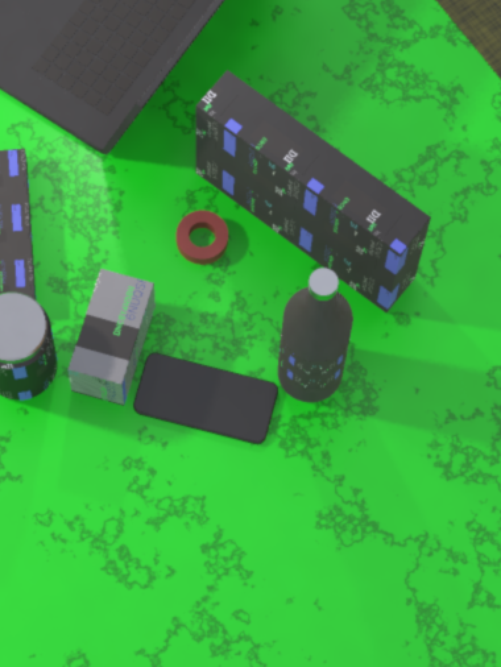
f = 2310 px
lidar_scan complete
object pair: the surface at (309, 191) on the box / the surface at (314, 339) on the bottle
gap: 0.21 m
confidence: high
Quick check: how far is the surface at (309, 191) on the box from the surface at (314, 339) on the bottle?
0.21 m
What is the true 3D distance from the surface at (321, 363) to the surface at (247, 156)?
0.3 m
